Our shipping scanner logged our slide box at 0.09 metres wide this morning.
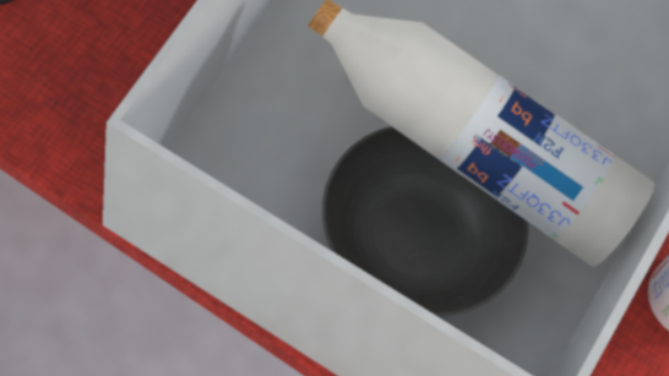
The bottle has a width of 0.09 metres.
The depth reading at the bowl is 1.49 metres.
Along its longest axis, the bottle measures 0.31 metres.
